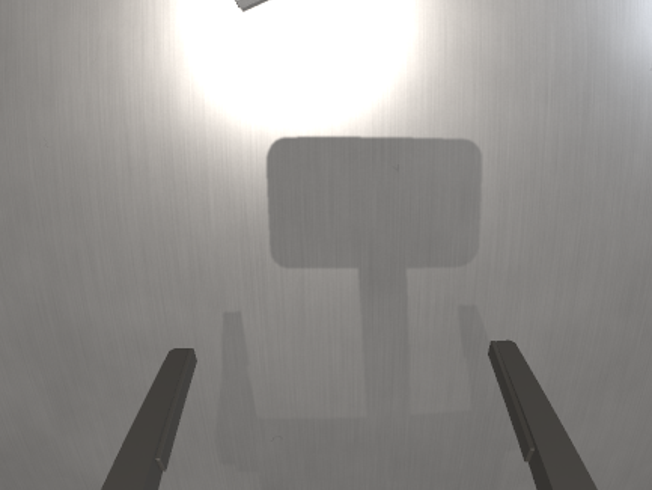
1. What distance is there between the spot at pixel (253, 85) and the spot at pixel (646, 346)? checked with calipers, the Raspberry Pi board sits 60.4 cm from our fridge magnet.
about 19.4 cm
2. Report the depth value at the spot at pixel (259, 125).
about 15.5 cm
